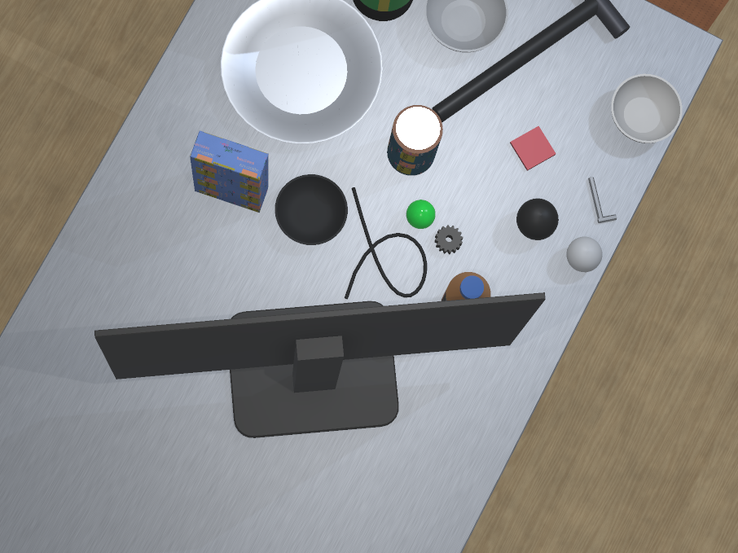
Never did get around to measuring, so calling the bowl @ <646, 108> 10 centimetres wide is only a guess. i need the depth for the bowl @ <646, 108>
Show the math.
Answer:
Actual size ≈ 9.7 cm
Endpoints: (611, 108), (682, 108)
Size in pixels = 682 − 611 = 71 px
Focal length ≈ 1880 px
Distance = focal length × actual size / size in pixels = 1880 × 9.7 / 71 = 256.8 cm
